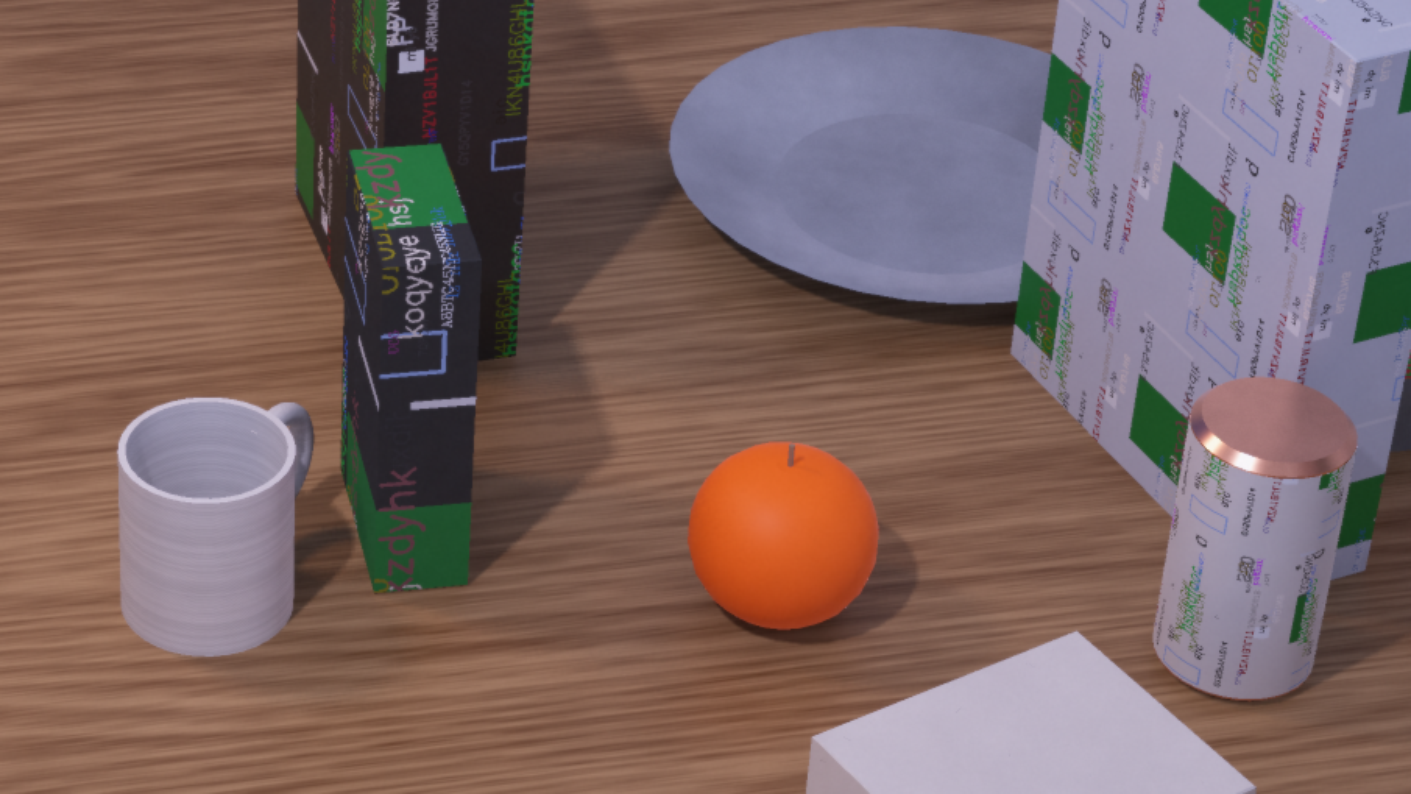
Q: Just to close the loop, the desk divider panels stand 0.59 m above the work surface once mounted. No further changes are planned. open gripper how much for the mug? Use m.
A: Looks like 0.07 m.
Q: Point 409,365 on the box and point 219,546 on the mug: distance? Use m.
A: Looks like 0.11 m.
